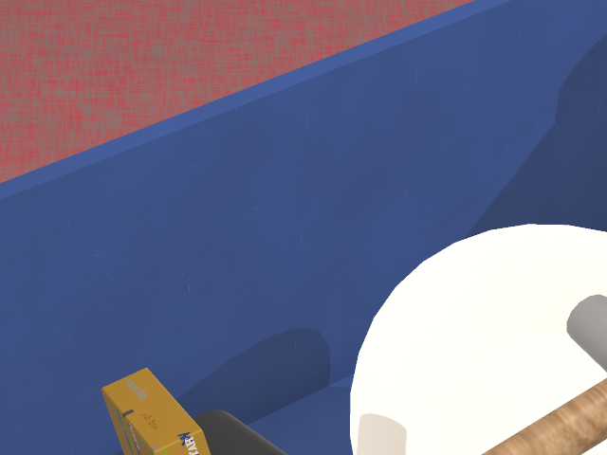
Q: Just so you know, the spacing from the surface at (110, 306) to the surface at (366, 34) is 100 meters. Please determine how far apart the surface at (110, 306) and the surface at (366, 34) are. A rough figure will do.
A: About 1.7 meters, going by the photo. Is 100 meters a typo?
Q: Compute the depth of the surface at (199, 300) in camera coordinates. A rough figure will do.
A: About 1.21 meters
